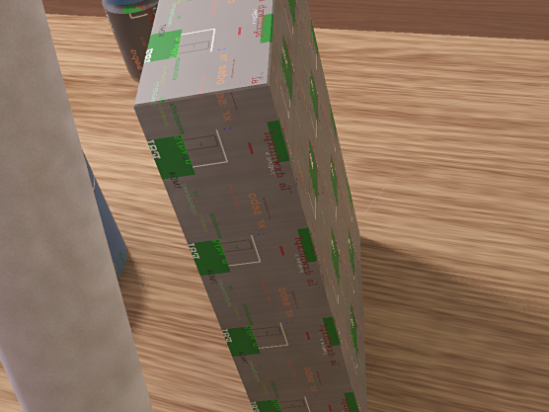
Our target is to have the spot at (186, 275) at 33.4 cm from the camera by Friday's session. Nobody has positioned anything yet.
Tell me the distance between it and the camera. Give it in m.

approximately 0.681 m

